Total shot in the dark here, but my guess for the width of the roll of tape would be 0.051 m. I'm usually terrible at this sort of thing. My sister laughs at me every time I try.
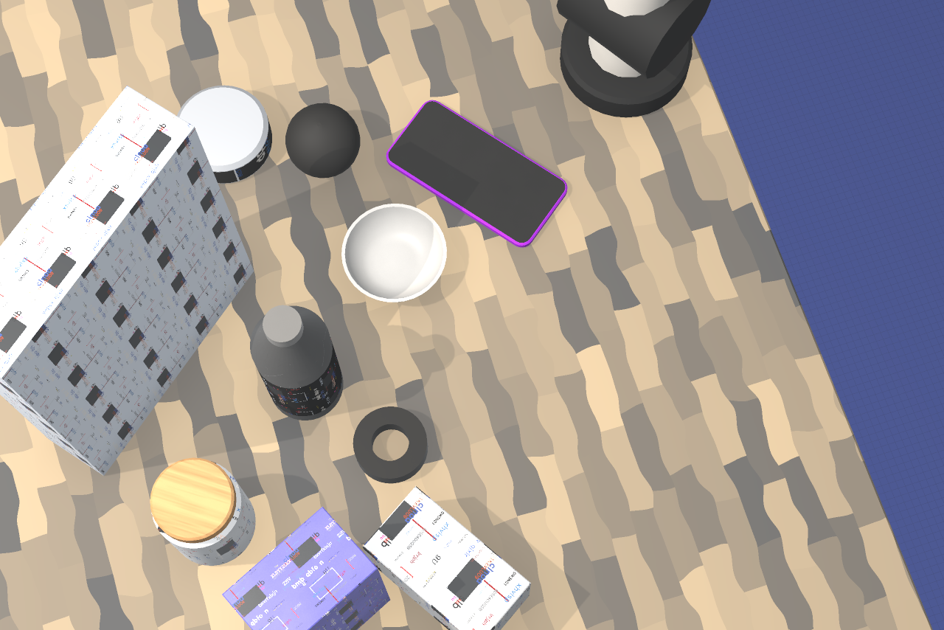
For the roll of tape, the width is 0.062 m.
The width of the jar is 0.069 m.
